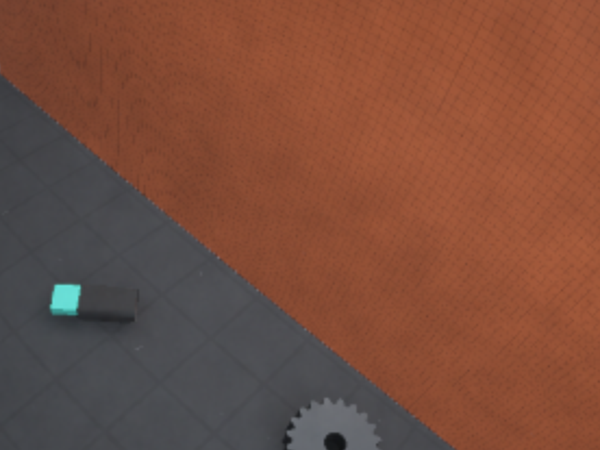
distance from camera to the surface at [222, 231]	89 cm
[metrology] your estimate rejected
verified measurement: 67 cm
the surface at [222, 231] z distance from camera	67 cm
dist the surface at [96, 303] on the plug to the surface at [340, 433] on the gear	12.5 cm
